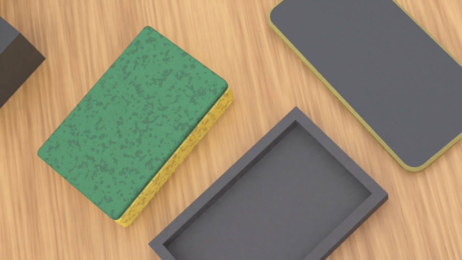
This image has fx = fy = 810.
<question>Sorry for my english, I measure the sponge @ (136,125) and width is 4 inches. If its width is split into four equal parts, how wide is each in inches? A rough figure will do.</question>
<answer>1 inch</answer>
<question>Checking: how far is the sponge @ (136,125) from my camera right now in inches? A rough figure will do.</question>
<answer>27 inches</answer>
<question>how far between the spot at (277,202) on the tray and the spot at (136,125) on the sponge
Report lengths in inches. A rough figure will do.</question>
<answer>5 inches</answer>
